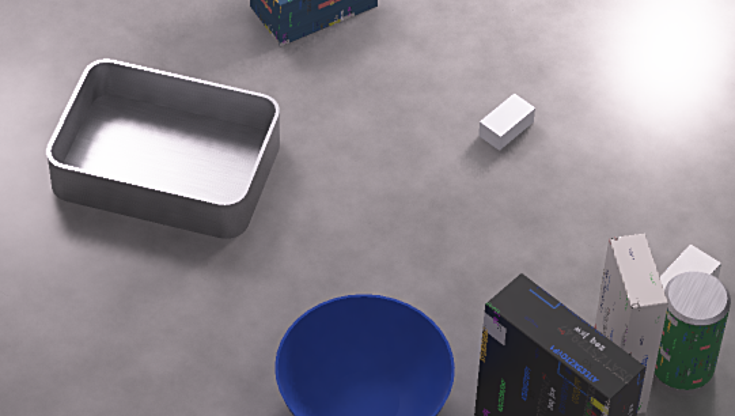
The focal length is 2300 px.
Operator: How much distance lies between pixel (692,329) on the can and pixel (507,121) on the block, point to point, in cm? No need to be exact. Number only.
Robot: 39
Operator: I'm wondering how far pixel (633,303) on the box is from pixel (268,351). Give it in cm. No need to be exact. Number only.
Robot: 41
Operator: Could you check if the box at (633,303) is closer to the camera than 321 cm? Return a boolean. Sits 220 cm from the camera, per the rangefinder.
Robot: True
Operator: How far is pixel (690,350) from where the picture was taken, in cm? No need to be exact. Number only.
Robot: 231
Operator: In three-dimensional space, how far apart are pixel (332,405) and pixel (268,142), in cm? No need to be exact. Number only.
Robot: 32
